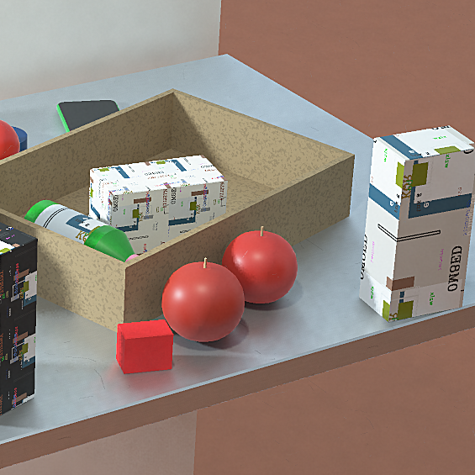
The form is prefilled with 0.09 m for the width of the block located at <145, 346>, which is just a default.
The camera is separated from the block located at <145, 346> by 2.01 m.
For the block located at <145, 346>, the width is 0.05 m.
